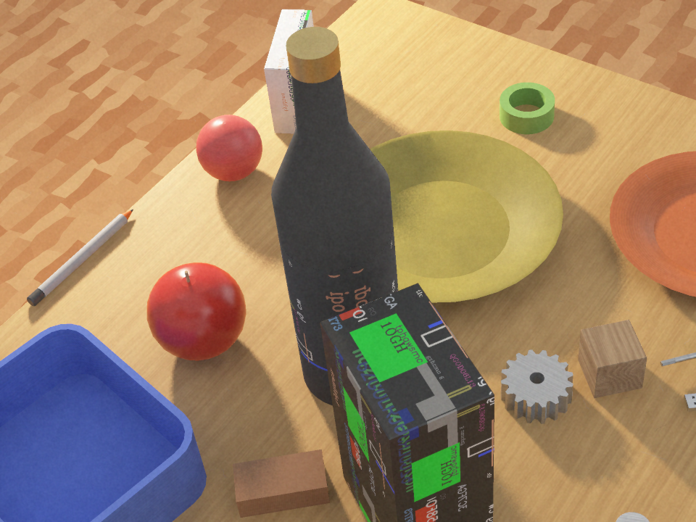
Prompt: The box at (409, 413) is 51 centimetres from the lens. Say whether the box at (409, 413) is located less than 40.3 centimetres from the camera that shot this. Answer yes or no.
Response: No.

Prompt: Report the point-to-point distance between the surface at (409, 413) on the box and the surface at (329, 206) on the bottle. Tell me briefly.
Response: 10.9 centimetres

